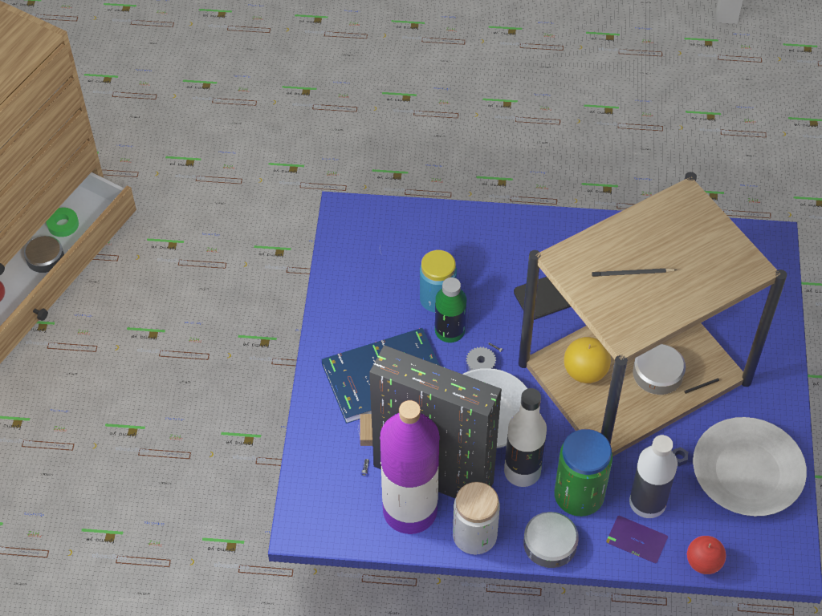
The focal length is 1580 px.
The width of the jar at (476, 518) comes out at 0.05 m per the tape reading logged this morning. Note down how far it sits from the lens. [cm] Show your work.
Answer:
Actual size = 5.0 cm (given)
Edges: (454, 517), (498, 519)
Apparent size = √((498 - 454)² + (519 - 517)²) = 44 px
Depth = focal length × actual size / apparent size = 1580 × 5.0 / 44 = 179.5 cm
